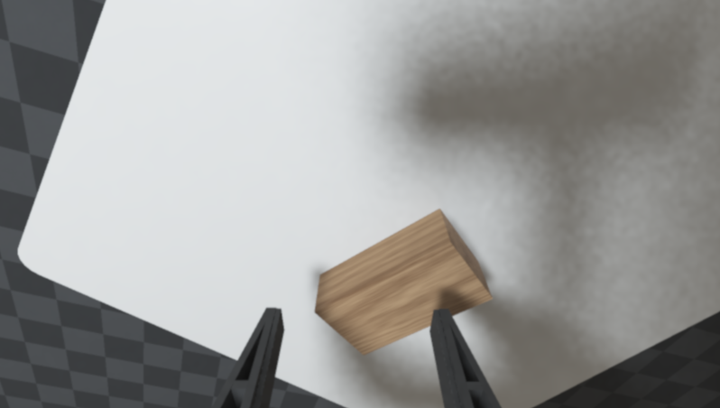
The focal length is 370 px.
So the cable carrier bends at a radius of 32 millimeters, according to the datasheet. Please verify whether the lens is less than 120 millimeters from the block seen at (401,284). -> no
